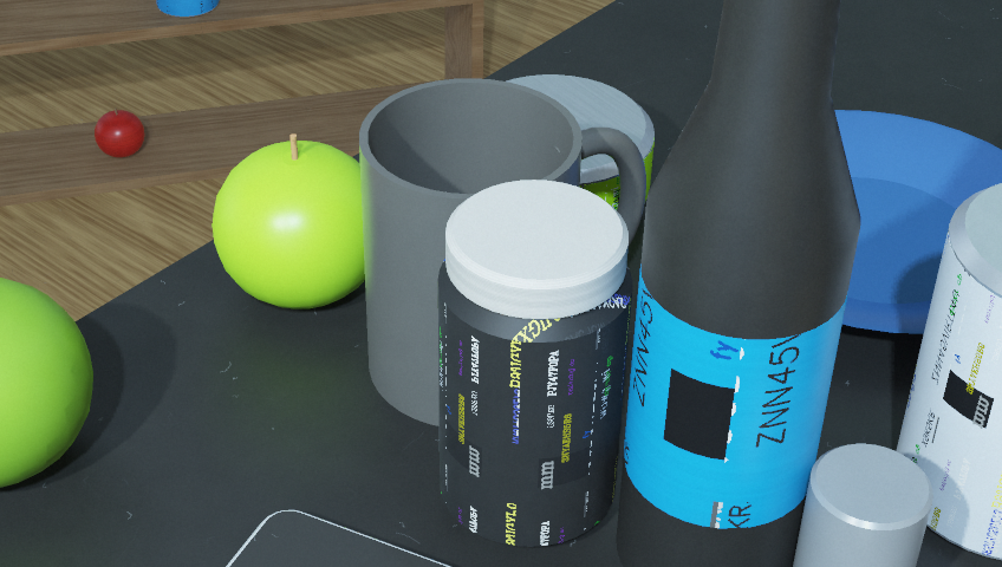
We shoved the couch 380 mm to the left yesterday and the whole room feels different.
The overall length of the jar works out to 121 mm.
